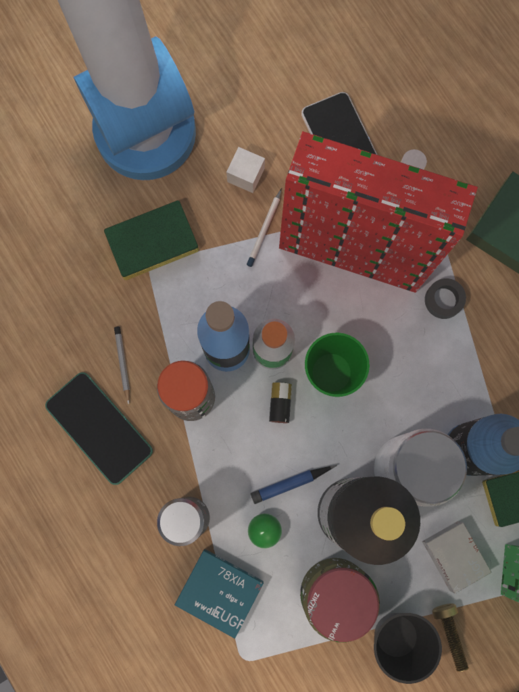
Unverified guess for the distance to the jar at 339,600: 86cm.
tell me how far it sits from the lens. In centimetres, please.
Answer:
~98.6cm
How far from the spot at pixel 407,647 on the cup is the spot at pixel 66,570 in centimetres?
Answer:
~43.7cm
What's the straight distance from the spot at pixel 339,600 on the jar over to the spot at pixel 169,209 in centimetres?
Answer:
~53.7cm
